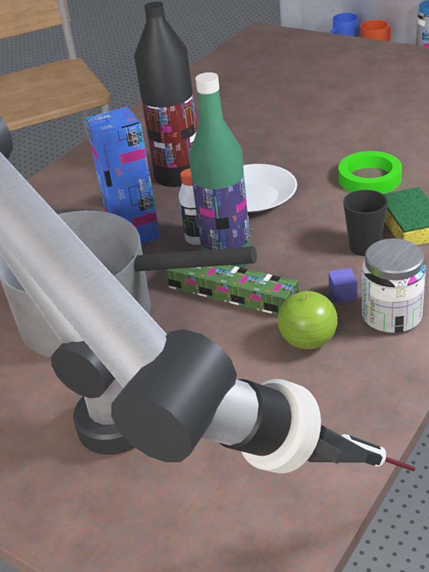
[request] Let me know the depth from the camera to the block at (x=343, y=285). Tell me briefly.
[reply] 115.8 centimetres, roughly.
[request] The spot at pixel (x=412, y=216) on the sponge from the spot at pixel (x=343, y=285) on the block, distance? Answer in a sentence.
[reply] It comes to 19.2 centimetres.
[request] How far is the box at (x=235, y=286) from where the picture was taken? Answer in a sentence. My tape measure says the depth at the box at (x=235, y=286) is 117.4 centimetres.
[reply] No need to estimate: it's 117.4 centimetres.
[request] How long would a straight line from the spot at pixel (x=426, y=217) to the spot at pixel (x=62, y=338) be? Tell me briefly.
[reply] 61.8 centimetres
